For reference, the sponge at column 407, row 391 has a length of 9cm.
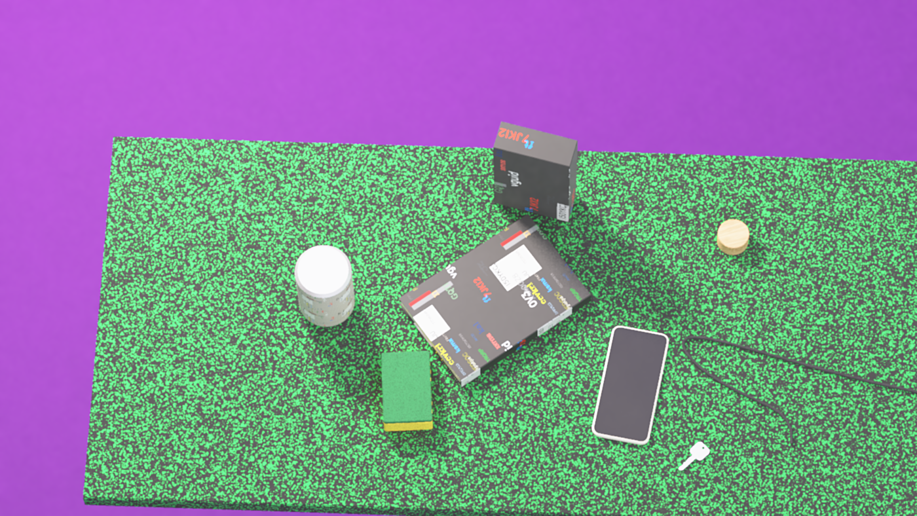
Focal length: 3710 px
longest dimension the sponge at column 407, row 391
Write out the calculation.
Real size = 9.0 cm (from the question)
So the length is 9.0 cm.
